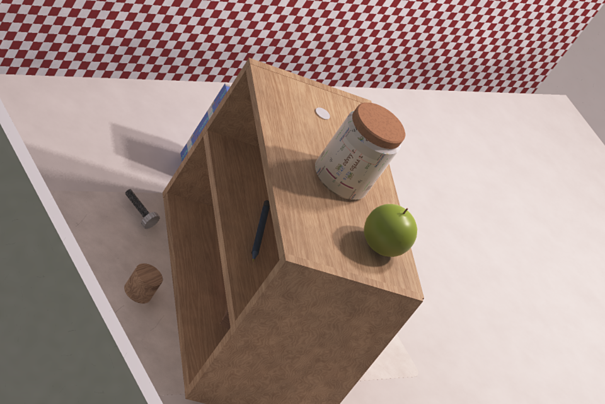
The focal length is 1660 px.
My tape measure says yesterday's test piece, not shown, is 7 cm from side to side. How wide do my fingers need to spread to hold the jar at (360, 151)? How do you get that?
Depth ≈ 227.1 cm
Edge pixels: (336, 133), (384, 169)
Apparent size = √((384 − 336)² + (169 − 133)²) = 60 px
Actual size = depth × apparent size / focal length = 227.1 × 60 / 1660 = 8.2 cm
